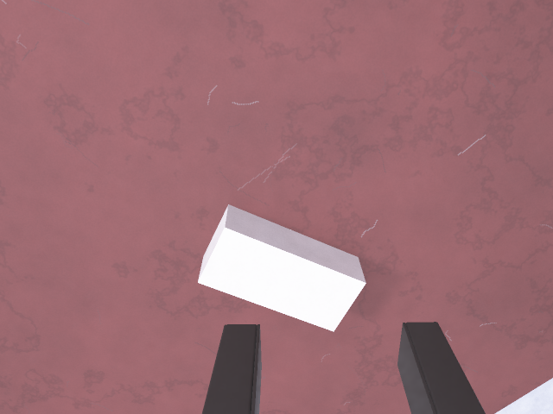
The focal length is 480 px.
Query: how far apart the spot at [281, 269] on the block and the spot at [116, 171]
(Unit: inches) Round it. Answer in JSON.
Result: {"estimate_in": 4}
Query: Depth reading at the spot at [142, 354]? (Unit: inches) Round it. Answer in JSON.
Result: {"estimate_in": 12}
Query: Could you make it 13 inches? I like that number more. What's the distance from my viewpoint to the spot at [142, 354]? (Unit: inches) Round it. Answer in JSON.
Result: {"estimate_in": 12}
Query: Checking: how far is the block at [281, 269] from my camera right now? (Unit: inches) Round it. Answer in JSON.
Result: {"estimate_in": 10}
